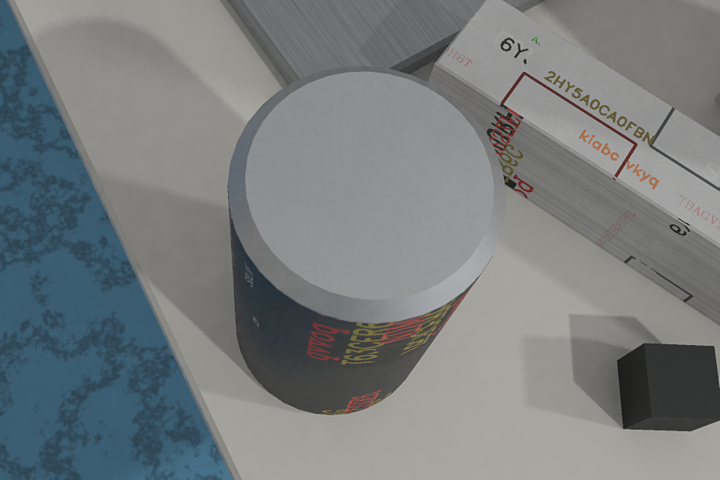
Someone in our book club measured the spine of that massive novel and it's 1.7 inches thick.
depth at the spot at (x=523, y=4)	14.7 inches
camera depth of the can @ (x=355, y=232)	8.1 inches
